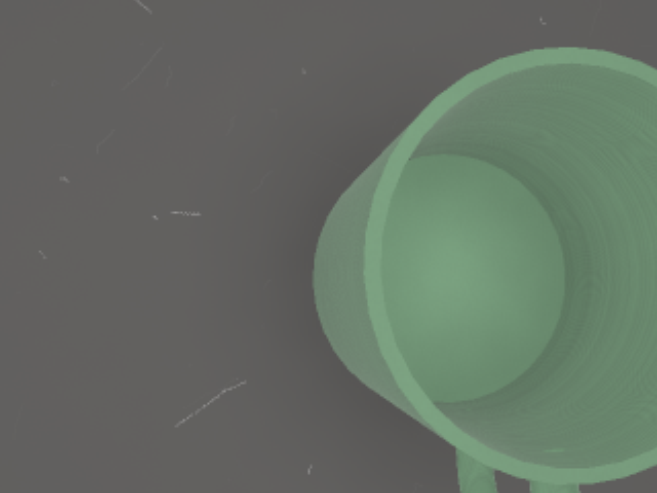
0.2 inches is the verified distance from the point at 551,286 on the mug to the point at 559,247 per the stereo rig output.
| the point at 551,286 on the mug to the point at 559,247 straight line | 0.2 inches |
